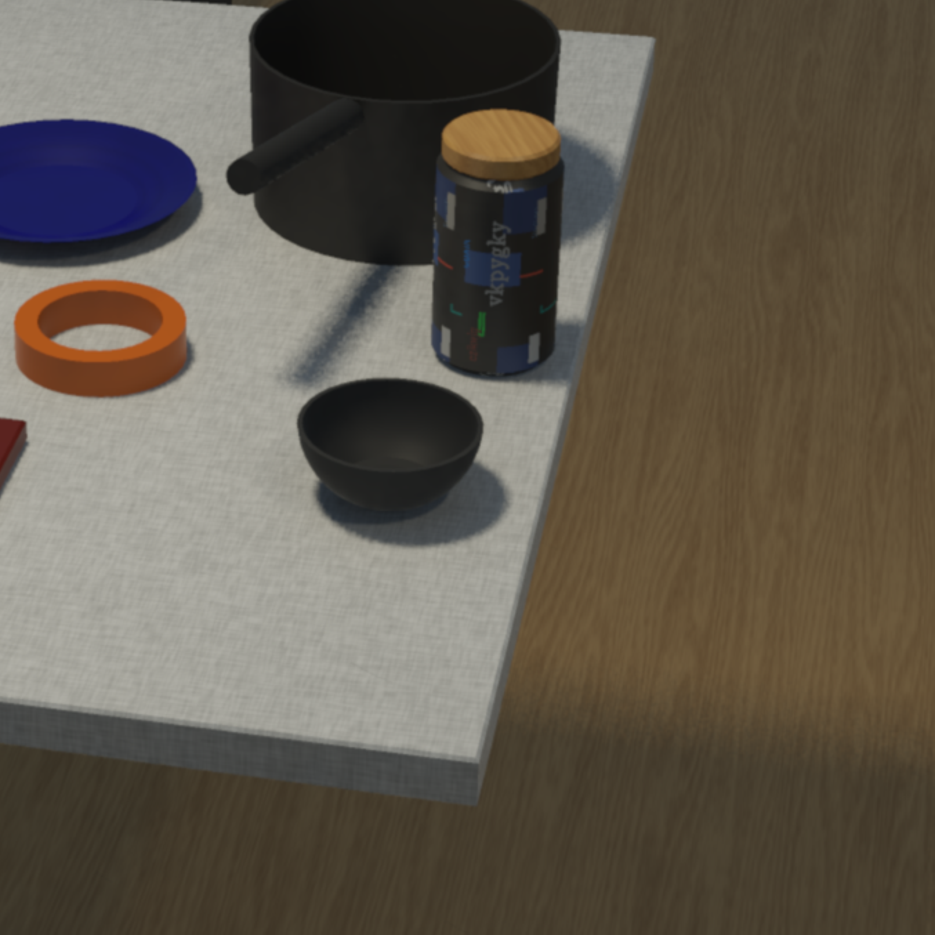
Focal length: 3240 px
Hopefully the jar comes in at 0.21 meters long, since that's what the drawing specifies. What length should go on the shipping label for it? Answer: Approx. 0.16 meters
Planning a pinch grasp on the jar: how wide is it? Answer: Approx. 0.07 meters
